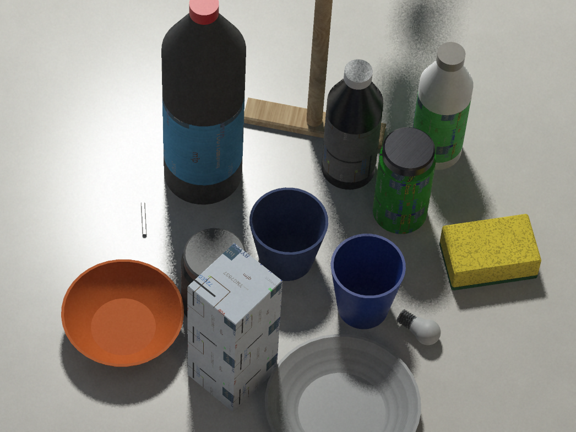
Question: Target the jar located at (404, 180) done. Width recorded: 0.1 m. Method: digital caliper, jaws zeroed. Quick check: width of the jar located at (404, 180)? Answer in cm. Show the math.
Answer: Real size = 10.0 cm (from the question)
Answer: 10.0 cm
